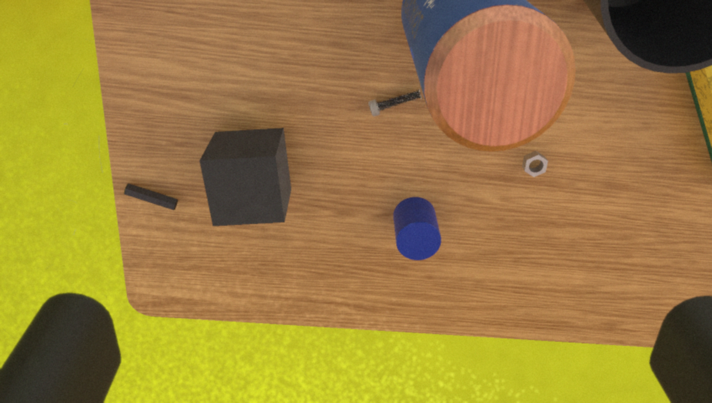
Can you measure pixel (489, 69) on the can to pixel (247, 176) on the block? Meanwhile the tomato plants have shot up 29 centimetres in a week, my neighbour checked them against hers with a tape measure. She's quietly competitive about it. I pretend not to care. 16.5 centimetres
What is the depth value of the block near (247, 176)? 33.1 centimetres
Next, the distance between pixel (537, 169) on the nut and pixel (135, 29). 24.7 centimetres
